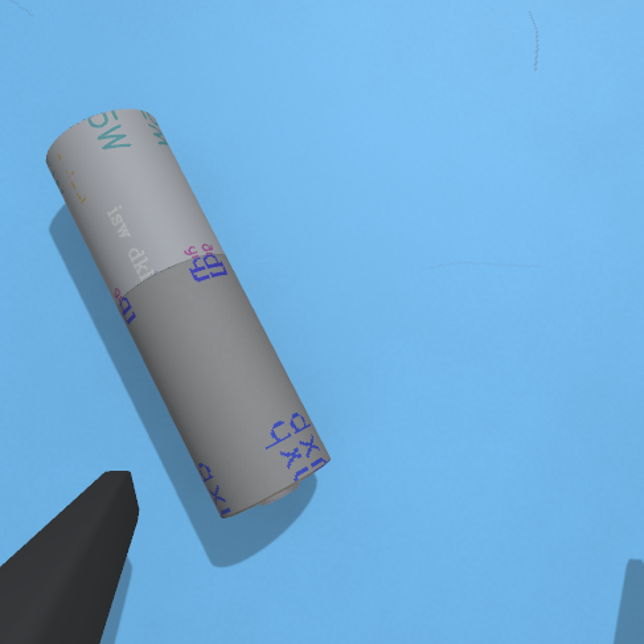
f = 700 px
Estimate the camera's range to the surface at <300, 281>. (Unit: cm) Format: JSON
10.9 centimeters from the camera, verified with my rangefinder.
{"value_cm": 10.9}

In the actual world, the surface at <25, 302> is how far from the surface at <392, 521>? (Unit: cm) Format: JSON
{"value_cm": 6.5}

